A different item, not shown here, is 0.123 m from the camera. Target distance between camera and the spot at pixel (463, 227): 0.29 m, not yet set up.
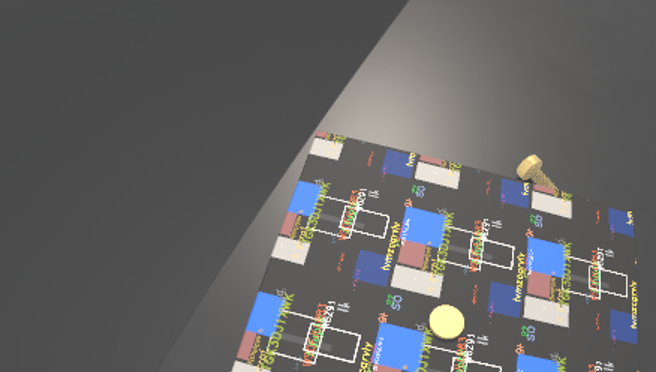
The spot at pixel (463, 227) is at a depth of 0.314 m.
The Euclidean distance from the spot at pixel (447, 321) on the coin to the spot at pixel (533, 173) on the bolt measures 0.214 m.
